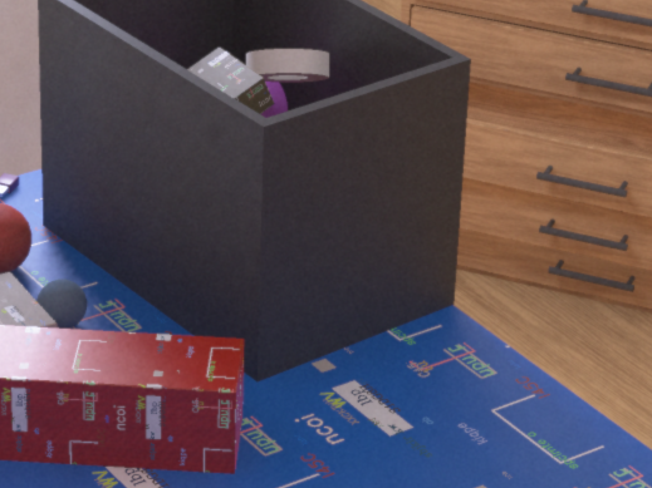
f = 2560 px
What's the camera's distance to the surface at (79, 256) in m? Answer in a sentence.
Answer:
The depth of the surface at (79, 256) is 2.1 m.
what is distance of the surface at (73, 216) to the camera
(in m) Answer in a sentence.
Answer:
In camera coordinates, the surface at (73, 216) has a depth of 2.1 m.
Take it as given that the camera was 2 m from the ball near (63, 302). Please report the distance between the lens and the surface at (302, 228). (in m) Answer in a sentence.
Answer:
The range from the camera to the surface at (302, 228) is 1.9 m.
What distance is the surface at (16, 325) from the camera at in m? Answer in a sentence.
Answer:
The distance from the camera to the surface at (16, 325) is 2 m.
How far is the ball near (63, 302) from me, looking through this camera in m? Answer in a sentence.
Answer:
Relative to the camera, the ball near (63, 302) sits at a depth of 2 m.
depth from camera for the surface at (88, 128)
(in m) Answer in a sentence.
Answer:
The distance between the lens and the surface at (88, 128) is 2.1 m.
